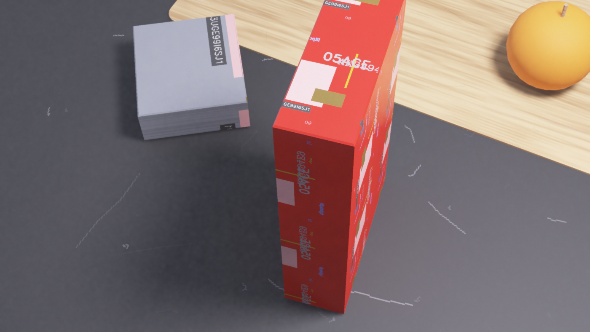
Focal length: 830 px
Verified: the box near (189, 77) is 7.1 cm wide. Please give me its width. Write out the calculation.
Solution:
True size ≈ 7.1 cm (your figure)
So the width is 7.1 cm.
